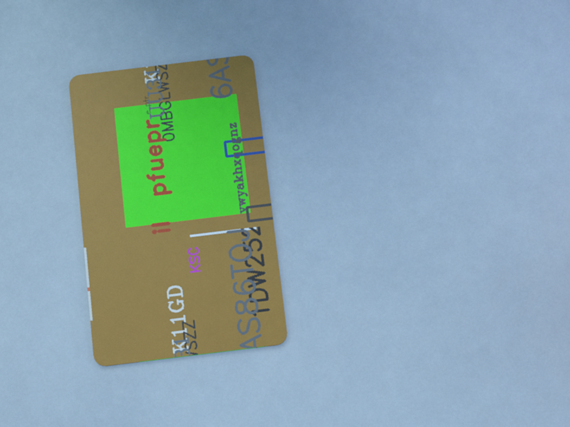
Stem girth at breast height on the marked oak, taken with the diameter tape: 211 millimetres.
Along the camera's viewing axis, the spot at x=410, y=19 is 455 millimetres out.
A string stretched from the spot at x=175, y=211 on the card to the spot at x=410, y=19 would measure 89 millimetres.
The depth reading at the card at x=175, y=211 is 440 millimetres.
